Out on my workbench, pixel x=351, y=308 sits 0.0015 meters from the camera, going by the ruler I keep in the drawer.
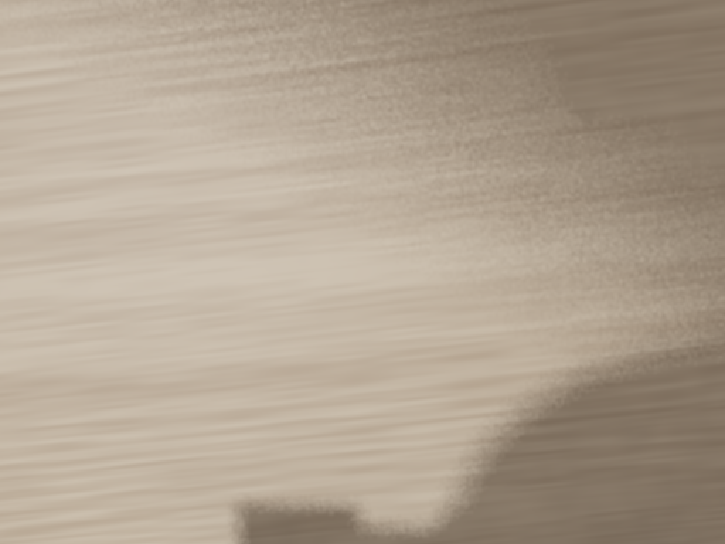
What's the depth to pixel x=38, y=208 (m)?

0.118 meters

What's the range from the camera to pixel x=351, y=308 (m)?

It looks closer to 0.119 meters, so I'd double-check that 0.0015 meters.

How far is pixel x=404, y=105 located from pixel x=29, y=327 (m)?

0.074 meters

